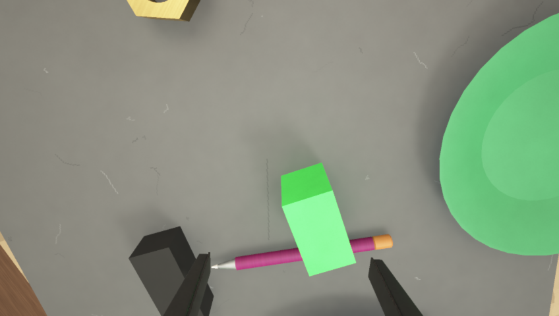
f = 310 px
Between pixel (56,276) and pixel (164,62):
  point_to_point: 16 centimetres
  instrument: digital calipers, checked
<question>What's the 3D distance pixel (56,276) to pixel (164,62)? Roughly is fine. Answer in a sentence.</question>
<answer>The vector from pixel (56,276) to pixel (164,62) has a length of 16 centimetres.</answer>
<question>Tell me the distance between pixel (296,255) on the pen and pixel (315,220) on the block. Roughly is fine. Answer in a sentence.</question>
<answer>The segment joining pixel (296,255) on the pen and pixel (315,220) on the block has a length of 5 centimetres.</answer>
